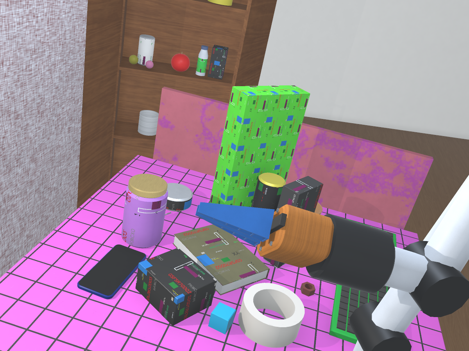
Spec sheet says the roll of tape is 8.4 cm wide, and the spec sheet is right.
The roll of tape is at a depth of 62.5 cm.
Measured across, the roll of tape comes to 8.4 cm.
